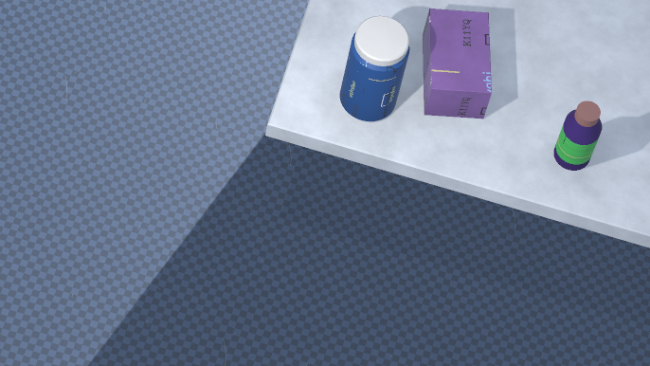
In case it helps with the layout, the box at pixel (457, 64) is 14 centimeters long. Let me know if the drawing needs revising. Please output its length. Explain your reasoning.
True size ≈ 14.0 cm (as stated)
So the length is 14.0 cm.
